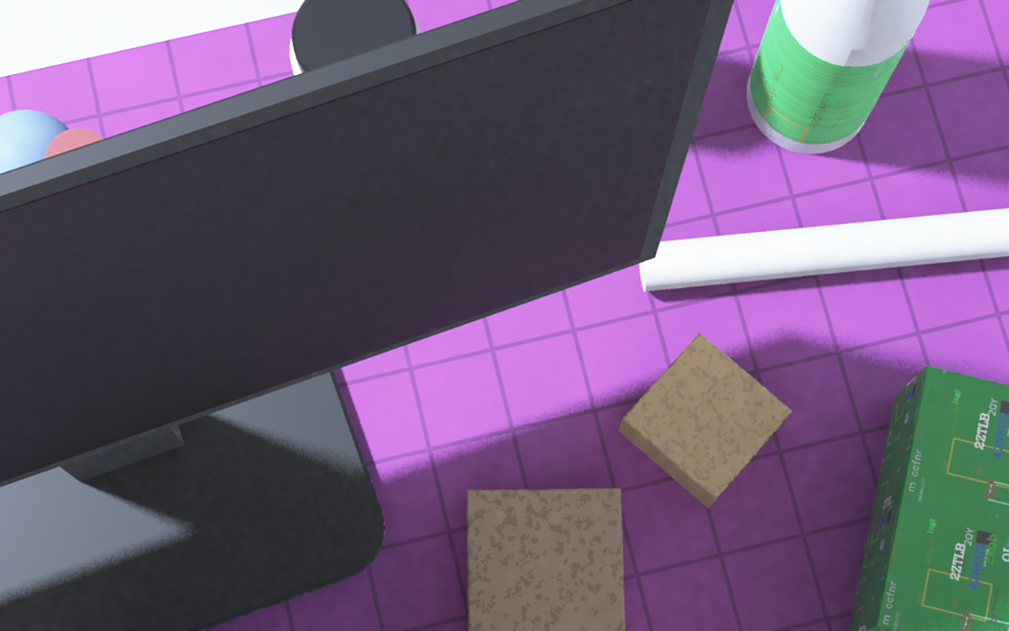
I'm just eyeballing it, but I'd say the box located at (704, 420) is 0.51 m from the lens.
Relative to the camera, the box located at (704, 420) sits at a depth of 0.93 m.
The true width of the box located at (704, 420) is 0.06 m.
